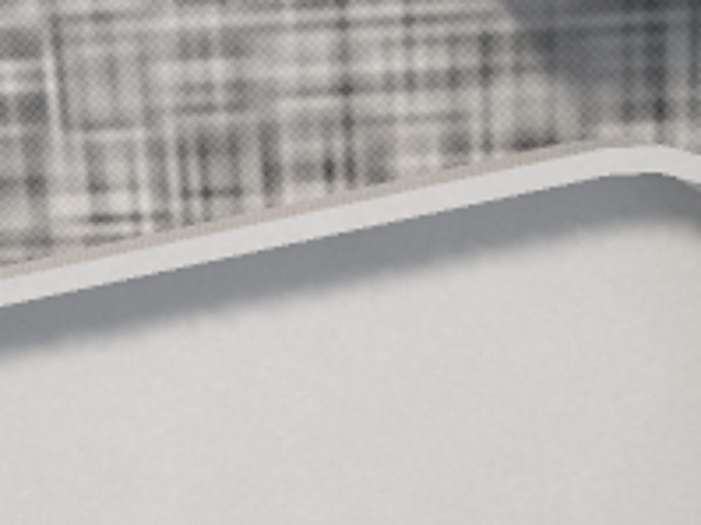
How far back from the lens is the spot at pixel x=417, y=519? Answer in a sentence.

I'd estimate 19 centimetres.

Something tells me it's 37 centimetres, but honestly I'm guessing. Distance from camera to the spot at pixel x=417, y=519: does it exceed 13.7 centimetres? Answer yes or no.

yes

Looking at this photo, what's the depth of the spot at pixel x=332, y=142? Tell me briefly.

Around 18 centimetres.

